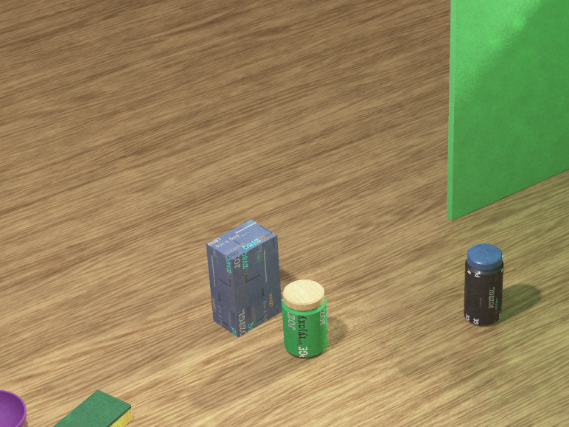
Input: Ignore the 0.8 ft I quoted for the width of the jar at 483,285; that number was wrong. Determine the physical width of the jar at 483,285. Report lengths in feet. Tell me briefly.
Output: Close to 0.2 ft.
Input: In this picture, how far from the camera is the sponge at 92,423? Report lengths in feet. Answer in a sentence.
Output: It's roughly 7.6 ft from the lens.
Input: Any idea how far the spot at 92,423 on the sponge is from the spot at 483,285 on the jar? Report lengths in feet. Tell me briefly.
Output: Looks like 2.1 ft.
